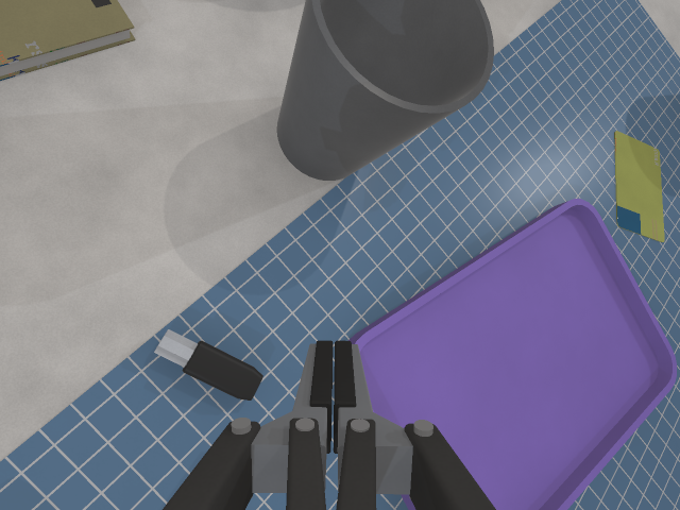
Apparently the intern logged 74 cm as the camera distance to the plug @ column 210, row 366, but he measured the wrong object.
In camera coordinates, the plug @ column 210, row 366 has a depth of 20 cm.
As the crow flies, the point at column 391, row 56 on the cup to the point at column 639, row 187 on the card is 26 cm.
